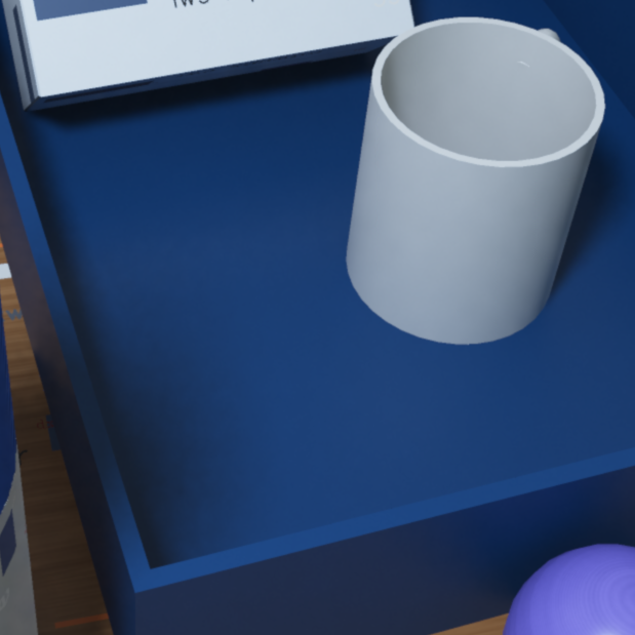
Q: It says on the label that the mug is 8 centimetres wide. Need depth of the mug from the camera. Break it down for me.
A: True size = 8.0 cm (as stated)
Edge pixels: (359, 164), (578, 197)
Apparent size = sqrt((578 - 359)^2 + (197 - 164)^2) = 221 px
Focal length ≈ 1430 px
Distance from the camera = focal length * true size / apparent size = 1430 * 8.0 / 221 = 51.8 cm
